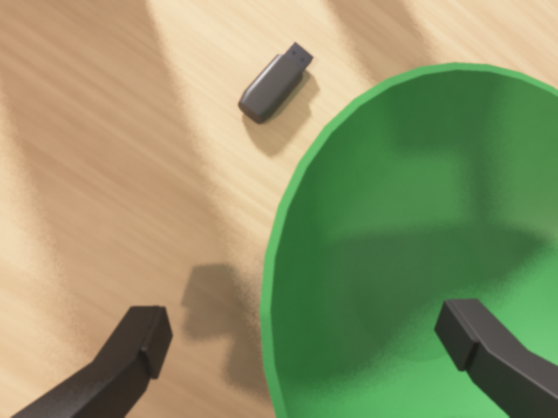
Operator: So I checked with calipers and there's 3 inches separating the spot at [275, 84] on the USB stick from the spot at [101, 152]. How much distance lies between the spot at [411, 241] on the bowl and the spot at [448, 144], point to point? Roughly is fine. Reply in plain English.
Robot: The Euclidean distance from the spot at [411, 241] on the bowl to the spot at [448, 144] measures 2 inches.
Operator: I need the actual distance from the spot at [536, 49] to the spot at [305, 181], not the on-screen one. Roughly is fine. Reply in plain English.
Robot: A string stretched from the spot at [536, 49] to the spot at [305, 181] would measure 7 inches.
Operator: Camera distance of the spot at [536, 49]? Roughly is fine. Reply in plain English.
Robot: In camera coordinates, the spot at [536, 49] has a depth of 7 inches.
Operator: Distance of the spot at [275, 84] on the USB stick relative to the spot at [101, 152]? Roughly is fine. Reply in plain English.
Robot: The direct distance between the spot at [275, 84] on the USB stick and the spot at [101, 152] works out to 3 inches.
